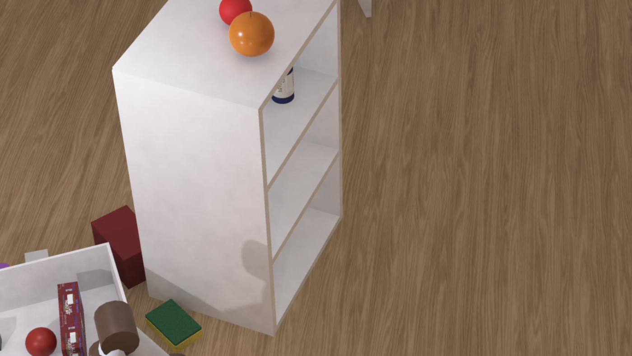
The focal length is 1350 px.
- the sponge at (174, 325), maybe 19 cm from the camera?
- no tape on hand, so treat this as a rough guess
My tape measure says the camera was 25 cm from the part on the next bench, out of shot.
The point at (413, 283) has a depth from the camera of 279 cm.
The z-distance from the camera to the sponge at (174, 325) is 268 cm.
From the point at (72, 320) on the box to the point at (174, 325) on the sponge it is 20 cm.
